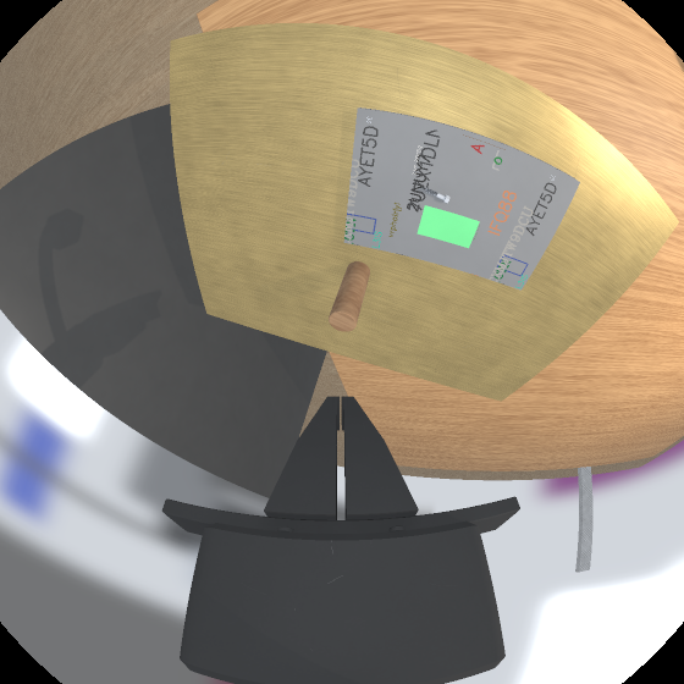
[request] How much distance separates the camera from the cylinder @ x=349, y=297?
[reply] Estimated at 24.5cm.
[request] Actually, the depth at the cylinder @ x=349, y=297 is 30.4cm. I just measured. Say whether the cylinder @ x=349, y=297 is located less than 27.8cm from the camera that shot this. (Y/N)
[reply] N
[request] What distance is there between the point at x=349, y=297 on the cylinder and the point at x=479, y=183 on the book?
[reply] 18.7cm
